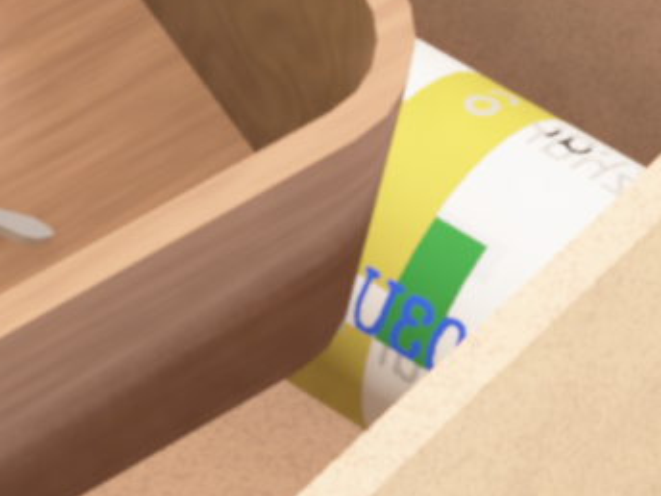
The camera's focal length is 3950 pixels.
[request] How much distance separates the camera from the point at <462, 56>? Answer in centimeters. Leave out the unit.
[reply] 80.4
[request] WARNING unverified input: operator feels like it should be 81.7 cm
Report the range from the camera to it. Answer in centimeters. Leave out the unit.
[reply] 80.4
